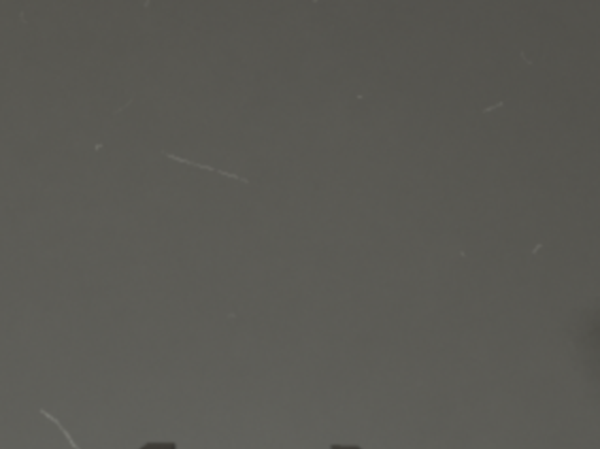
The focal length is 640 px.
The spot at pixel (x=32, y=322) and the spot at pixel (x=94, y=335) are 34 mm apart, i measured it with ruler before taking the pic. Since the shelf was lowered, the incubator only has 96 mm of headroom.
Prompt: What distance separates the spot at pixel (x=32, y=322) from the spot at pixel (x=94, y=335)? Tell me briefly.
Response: It comes to 34 mm.

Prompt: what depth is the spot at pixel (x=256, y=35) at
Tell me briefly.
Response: 479 mm from the camera.

